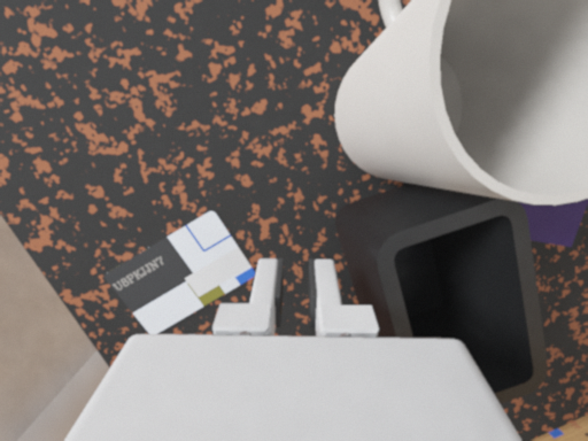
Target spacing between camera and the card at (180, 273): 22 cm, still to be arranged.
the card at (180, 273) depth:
20 cm
